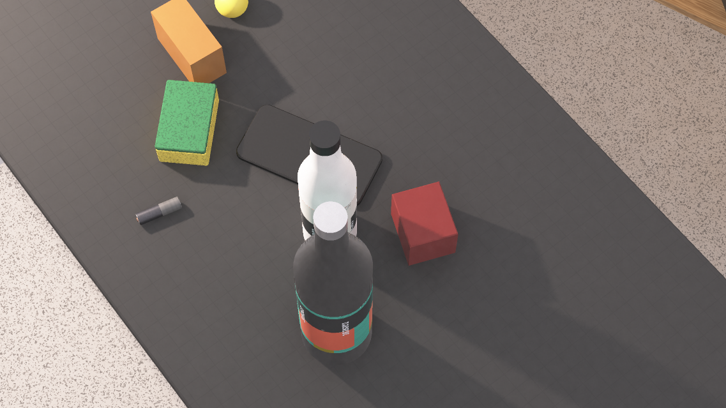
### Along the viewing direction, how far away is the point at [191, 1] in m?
1.62 meters

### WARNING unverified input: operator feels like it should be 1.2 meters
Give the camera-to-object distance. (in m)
1.62 meters

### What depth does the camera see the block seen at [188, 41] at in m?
1.53 meters

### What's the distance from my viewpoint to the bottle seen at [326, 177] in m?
1.33 meters

